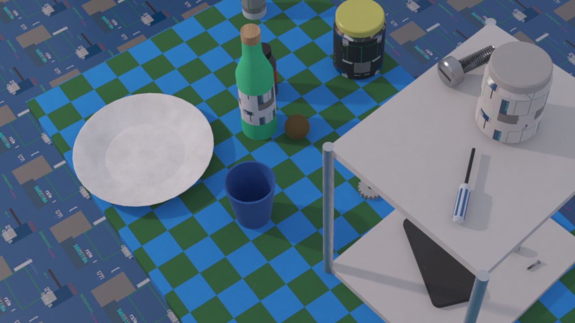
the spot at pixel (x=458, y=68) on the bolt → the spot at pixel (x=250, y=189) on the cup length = 42.8 centimeters
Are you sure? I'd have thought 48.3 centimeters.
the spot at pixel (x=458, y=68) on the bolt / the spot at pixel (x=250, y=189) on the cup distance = 42.8 centimeters
